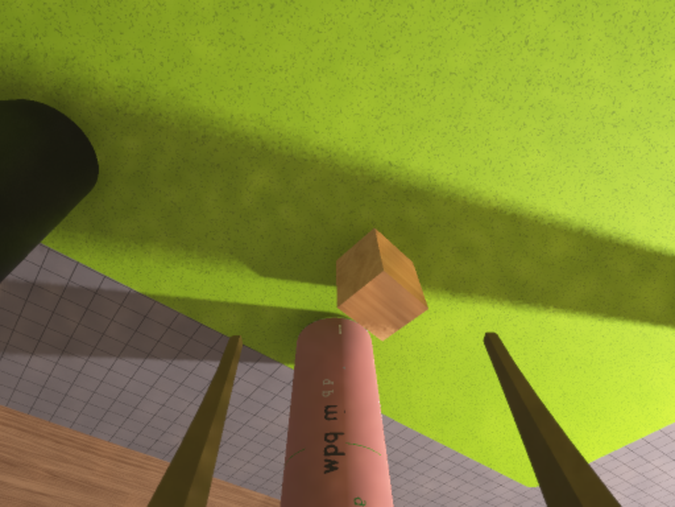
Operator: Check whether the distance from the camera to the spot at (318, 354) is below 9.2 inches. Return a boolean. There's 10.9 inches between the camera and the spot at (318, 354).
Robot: False.
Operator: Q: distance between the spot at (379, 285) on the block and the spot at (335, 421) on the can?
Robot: Roughly 3.5 inches.
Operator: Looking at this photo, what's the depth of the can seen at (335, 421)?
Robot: Roughly 9 inches.
